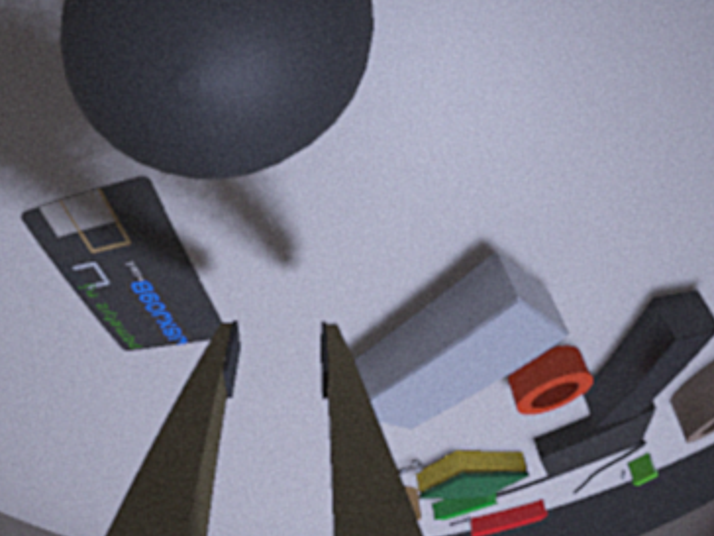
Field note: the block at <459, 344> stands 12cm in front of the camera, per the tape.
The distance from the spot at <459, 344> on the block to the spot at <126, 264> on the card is 9.5cm.
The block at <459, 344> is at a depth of 12cm.
